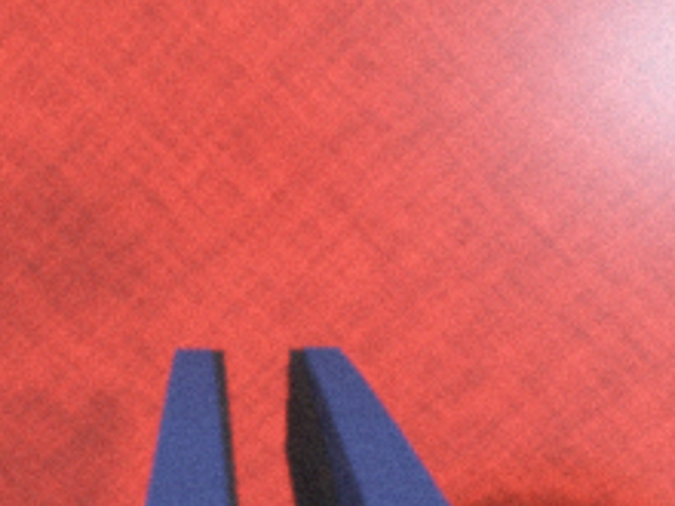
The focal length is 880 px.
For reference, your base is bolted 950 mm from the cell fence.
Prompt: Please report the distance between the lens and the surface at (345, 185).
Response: 199 mm

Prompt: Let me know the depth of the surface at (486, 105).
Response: 196 mm

